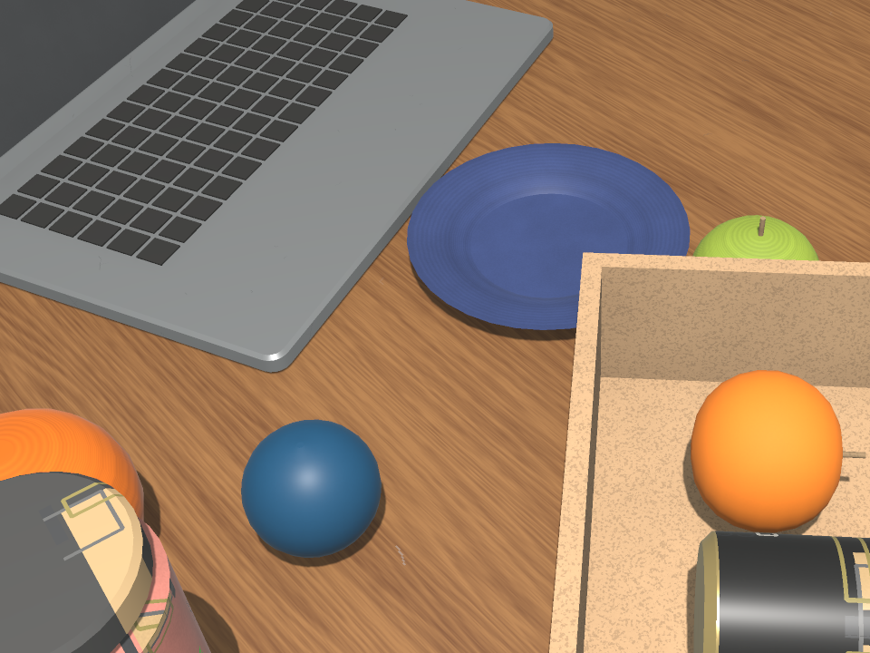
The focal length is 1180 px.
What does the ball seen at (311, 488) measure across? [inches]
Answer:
2.2
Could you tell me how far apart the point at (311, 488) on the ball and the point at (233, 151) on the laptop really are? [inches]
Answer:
11.2
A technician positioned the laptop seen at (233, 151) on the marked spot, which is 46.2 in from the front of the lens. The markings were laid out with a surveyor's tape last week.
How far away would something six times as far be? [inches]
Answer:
277.2
